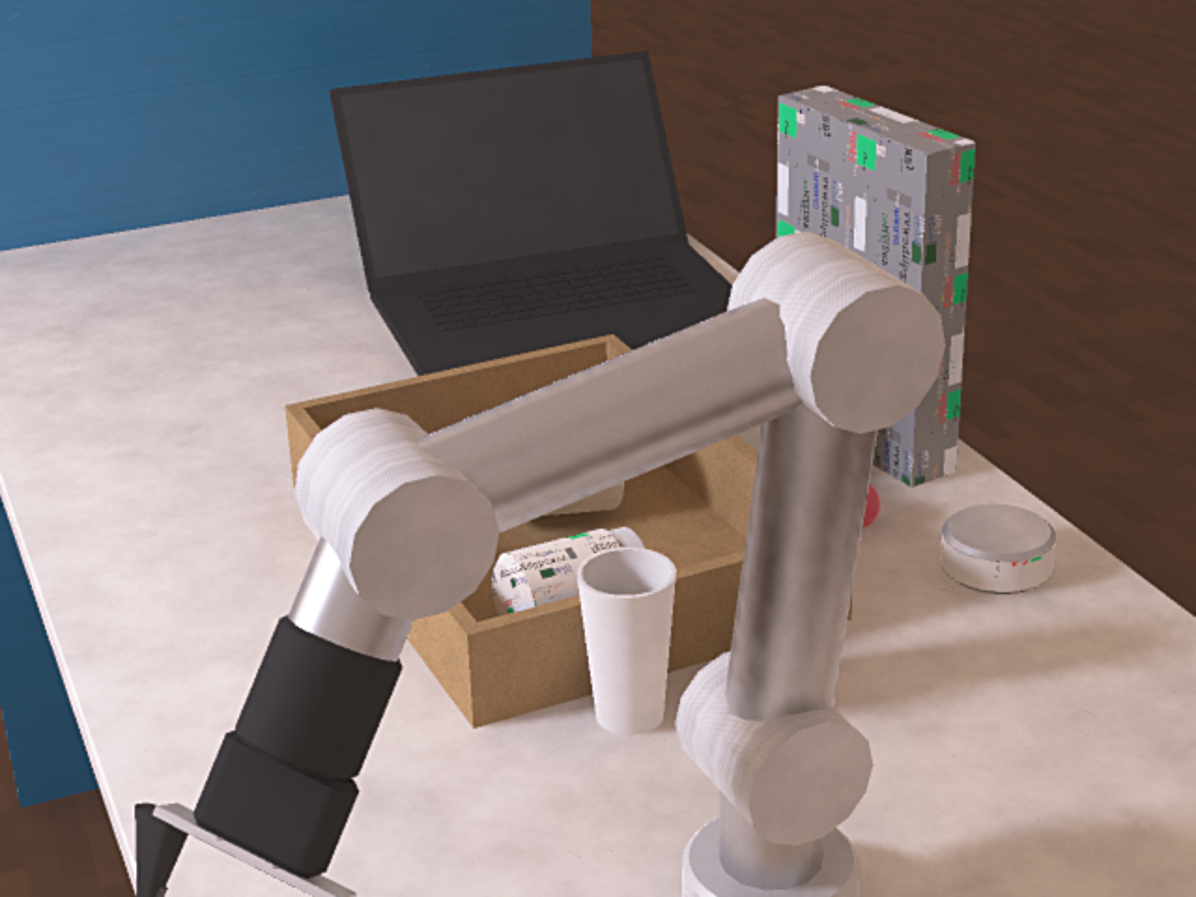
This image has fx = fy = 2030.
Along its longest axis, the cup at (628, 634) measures 0.12 meters.
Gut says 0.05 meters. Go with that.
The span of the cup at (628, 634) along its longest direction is 0.12 meters.
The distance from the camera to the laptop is 2.11 meters.
